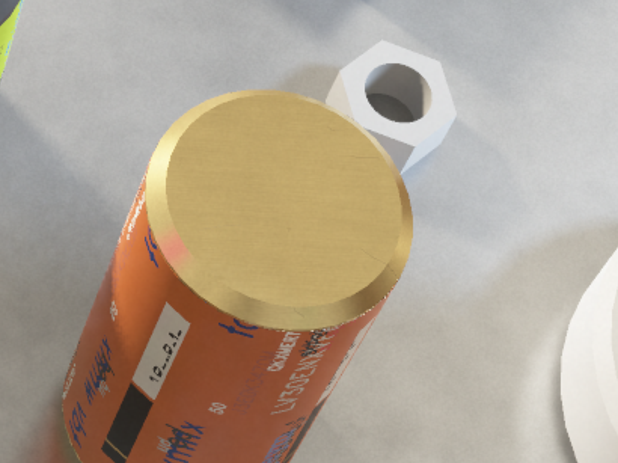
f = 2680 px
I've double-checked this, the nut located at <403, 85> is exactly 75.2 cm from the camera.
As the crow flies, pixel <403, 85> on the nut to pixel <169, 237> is 18.1 cm.
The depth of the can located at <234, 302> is 58.2 cm.
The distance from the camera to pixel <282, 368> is 60.1 cm.
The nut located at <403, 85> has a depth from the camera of 75.2 cm.
